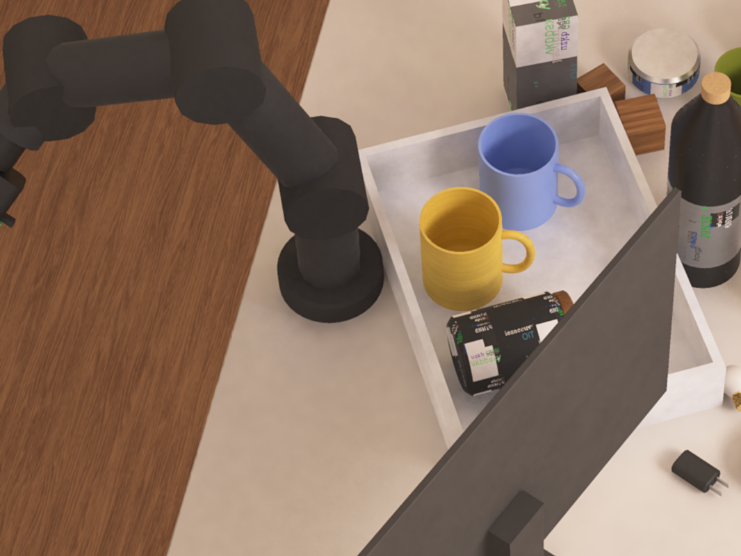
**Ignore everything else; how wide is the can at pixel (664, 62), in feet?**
0.3 ft

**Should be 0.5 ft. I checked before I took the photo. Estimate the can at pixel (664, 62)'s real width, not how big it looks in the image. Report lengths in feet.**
0.5 ft

